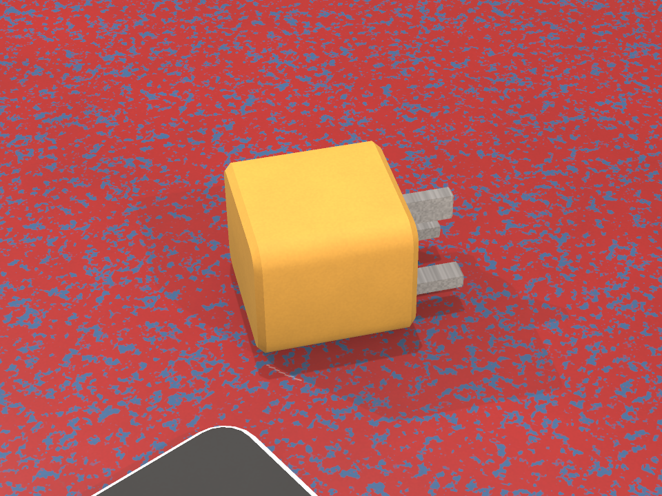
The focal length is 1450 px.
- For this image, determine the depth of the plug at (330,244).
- around 0.374 metres
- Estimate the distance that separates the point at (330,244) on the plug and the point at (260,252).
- around 0.018 metres
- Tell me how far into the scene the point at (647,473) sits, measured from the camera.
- around 0.362 metres
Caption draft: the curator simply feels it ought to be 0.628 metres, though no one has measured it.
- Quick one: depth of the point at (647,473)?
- around 0.362 metres
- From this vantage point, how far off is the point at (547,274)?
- around 0.419 metres
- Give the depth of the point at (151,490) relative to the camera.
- around 0.349 metres
